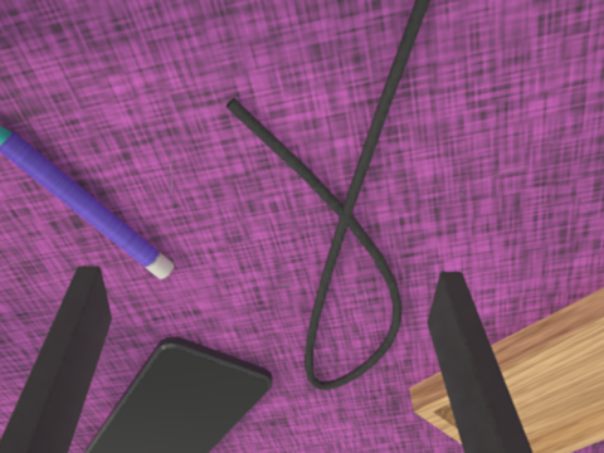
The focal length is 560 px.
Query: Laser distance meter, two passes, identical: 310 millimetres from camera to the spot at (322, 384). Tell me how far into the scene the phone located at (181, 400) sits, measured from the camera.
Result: 311 millimetres
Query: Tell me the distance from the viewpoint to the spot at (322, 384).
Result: 310 millimetres
